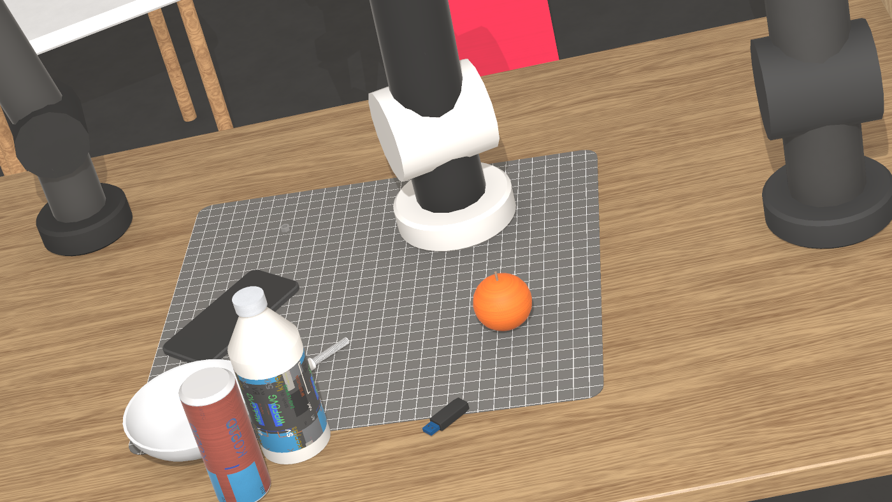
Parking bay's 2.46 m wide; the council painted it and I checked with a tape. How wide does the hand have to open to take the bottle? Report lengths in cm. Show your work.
Depth ≈ 167.9 cm
Edge pixels: (239, 386), (307, 363)
Apparent span = √((307 − 239)² + (386 − 363)²) = 72 px
Focal length ≈ 1800 px
Actual span = depth × apparent span / focal length = 167.9 × 72 / 1800 = 6.7 cm
